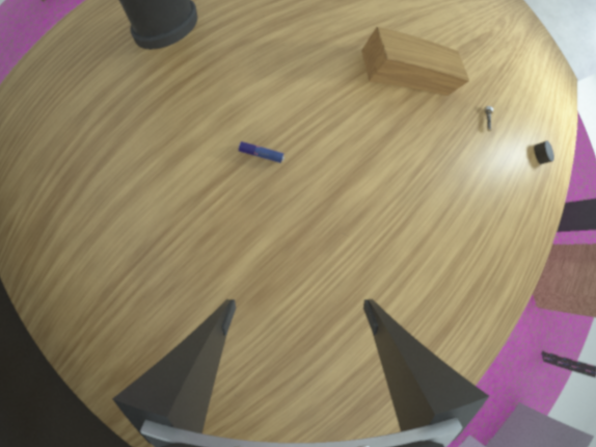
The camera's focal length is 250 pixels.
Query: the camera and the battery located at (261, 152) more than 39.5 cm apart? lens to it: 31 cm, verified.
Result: No
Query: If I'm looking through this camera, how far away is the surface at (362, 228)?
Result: ~34.2 cm
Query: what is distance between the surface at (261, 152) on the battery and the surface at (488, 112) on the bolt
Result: ~48.2 cm
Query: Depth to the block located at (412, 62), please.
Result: ~30 cm
